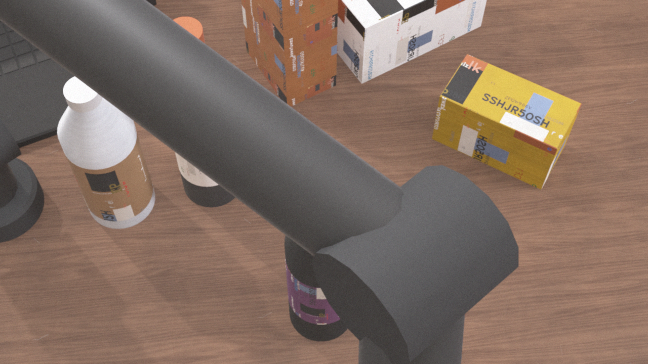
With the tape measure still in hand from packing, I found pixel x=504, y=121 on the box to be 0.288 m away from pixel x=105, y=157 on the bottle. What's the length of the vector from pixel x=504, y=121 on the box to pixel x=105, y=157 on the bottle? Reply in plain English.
Going straight from pixel x=504, y=121 on the box to pixel x=105, y=157 on the bottle covers 0.288 m.

